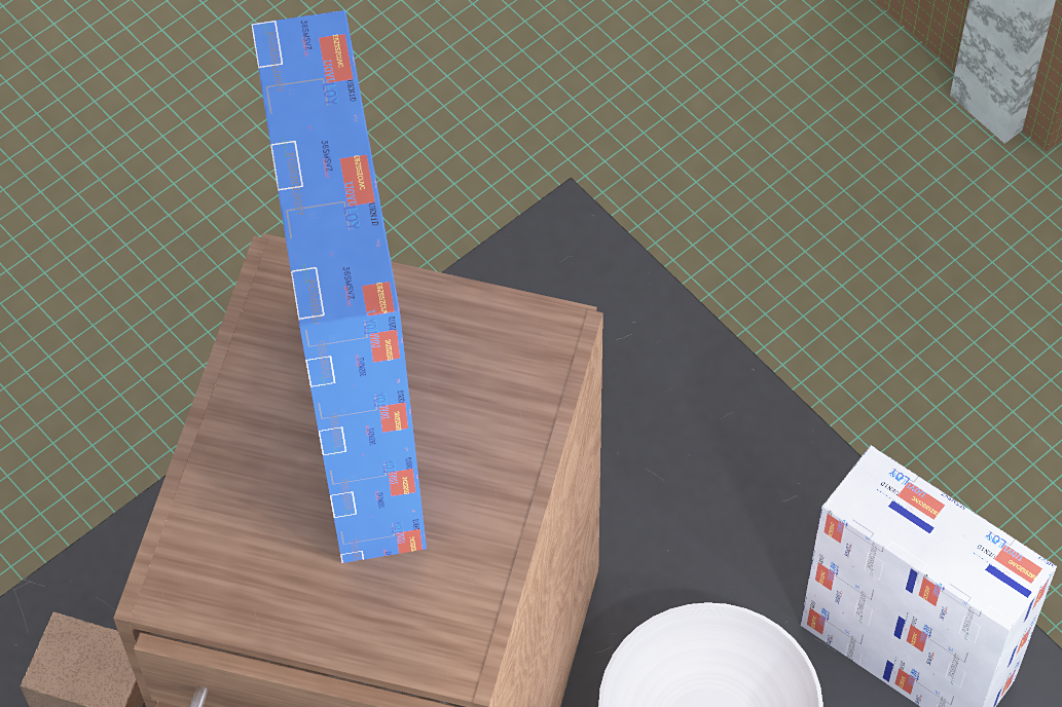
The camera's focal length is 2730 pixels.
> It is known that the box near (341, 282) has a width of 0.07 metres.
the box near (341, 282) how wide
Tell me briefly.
0.07 metres wide.
